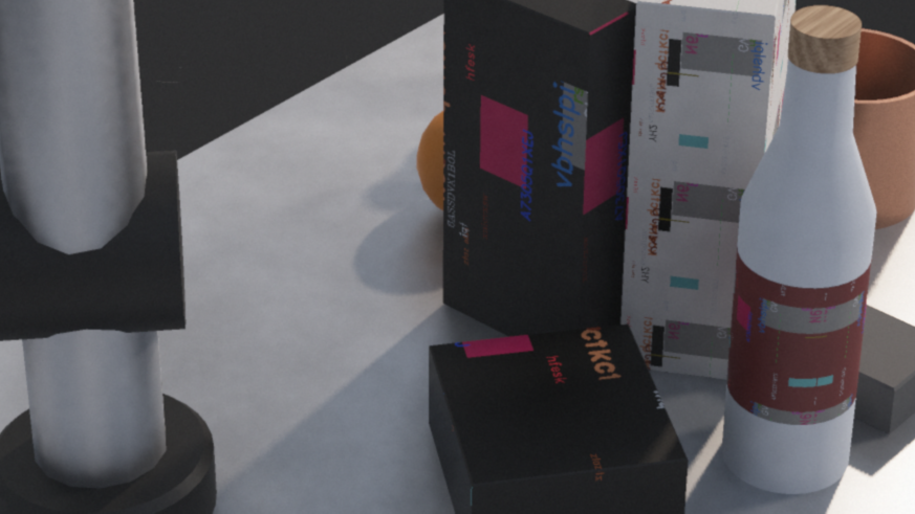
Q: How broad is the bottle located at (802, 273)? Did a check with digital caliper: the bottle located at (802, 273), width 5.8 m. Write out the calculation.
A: 5.8 m can't be right, so I'll go by the picture.
Depth ≈ 103.0 cm
Endpoints: (738, 242), (871, 256)
Apparent size = √((871 - 738)² + (256 - 242)²) = 134 px
Focal length ≈ 2330 px
Physical size = depth · apparent size / focal length = 103.0 · 134 / 2330 = 5.9 cm
